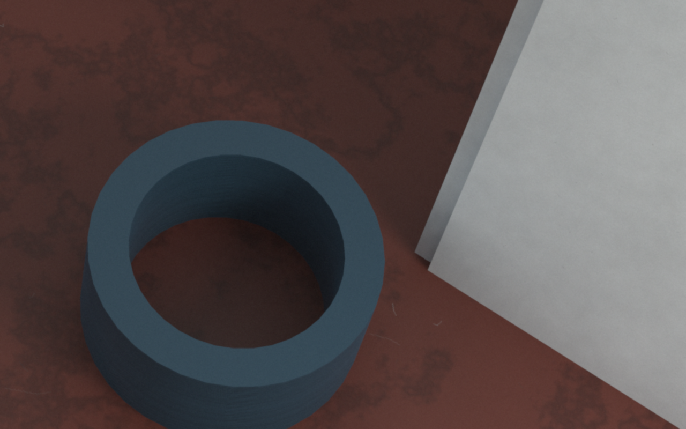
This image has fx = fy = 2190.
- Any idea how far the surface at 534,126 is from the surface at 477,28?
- They're about 6.7in apart.
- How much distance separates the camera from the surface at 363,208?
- The depth is 30.8in.
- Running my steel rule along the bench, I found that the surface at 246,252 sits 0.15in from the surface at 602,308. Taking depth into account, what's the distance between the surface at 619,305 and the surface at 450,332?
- Around 2.9in, point to point.
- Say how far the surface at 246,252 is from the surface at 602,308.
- It looks closer to 5.3in, so I'd double-check that 0.15in.
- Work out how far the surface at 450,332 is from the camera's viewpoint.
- I'd estimate 32.2in.
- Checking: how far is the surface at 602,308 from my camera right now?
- 30.7in, roughly.
